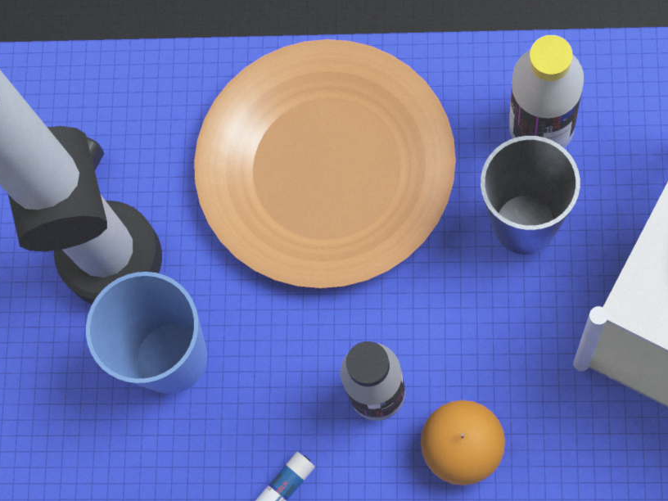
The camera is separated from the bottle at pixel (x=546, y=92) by 42.9 inches.
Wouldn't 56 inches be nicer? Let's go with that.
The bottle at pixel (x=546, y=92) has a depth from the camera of 42.9 inches.
